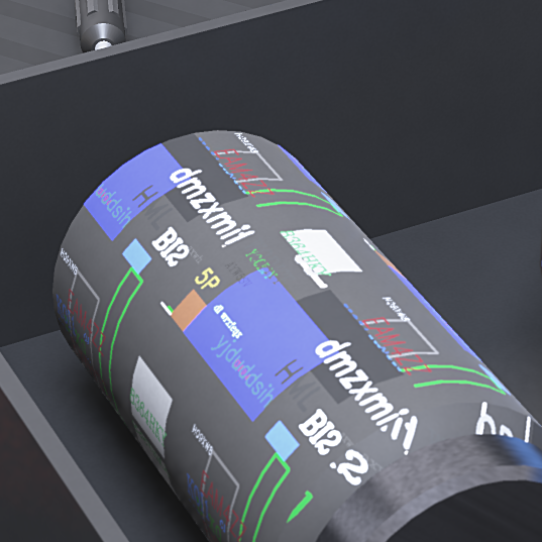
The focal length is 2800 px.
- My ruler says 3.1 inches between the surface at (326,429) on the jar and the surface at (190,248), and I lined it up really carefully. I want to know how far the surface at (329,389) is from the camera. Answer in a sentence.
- The surface at (329,389) has a depth from the camera of 24.9 inches.
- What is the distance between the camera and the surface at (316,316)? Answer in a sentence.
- The surface at (316,316) is at a depth of 25.7 inches.
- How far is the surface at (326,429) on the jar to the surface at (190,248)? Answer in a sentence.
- The Euclidean distance from the surface at (326,429) on the jar to the surface at (190,248) measures 3.1 inches.
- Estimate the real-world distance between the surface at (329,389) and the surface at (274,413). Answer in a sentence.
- In the real scene, the surface at (329,389) and the surface at (274,413) are separated by 0.6 inches, point to point.
